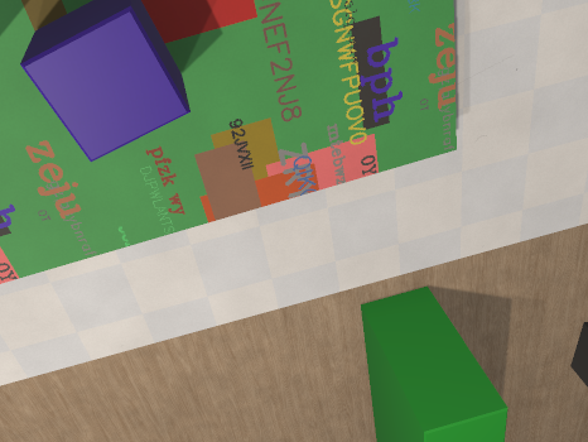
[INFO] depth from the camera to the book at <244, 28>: 0.2 m
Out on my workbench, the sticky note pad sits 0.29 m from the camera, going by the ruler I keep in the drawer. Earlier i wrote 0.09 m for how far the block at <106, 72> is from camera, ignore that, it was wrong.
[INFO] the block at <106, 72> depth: 0.16 m
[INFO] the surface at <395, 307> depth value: 1.48 m
